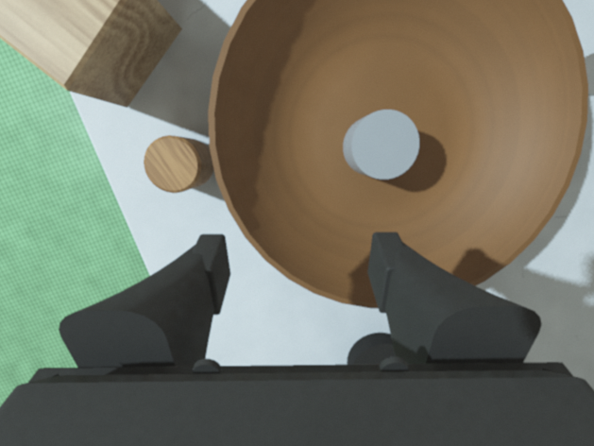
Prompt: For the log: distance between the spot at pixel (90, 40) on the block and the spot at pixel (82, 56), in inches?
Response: 0.3

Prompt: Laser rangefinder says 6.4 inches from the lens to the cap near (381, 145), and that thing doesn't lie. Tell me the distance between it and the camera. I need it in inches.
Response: 6.4

